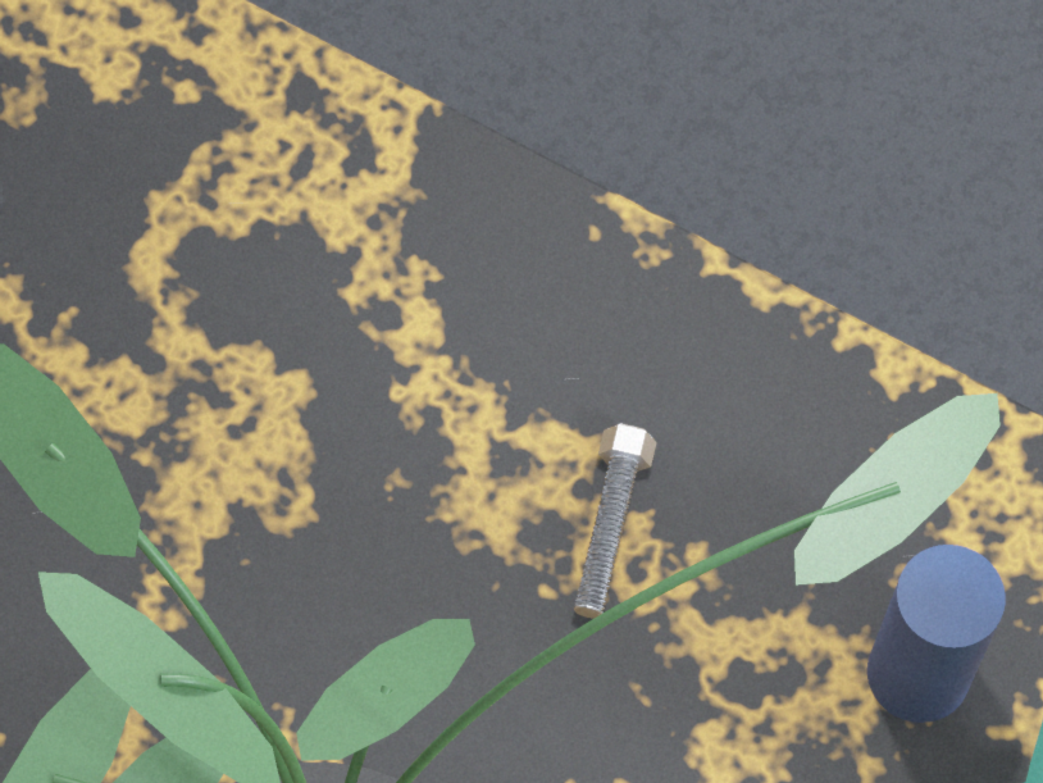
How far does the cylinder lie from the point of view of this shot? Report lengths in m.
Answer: 1.81 m.
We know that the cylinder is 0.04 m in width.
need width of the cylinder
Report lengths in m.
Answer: 0.04 m.
